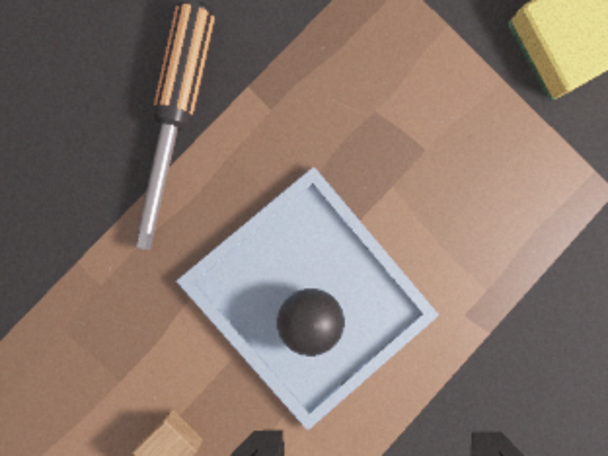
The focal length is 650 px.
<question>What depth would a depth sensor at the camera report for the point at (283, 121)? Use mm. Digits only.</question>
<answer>409</answer>
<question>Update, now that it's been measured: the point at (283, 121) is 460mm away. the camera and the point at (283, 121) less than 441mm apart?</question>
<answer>No</answer>
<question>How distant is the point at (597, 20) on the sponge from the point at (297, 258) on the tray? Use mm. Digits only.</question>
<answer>262</answer>
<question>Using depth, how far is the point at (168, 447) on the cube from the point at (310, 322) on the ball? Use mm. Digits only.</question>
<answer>122</answer>
